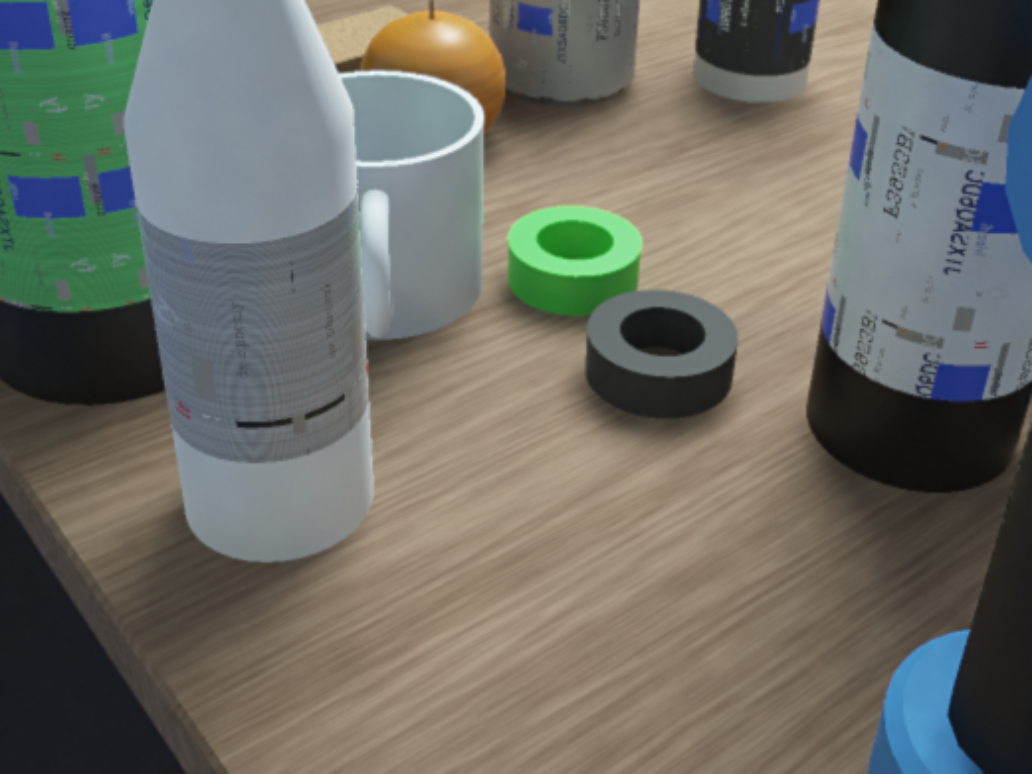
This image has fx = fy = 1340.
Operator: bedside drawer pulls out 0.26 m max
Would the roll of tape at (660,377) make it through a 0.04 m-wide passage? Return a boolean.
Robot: false
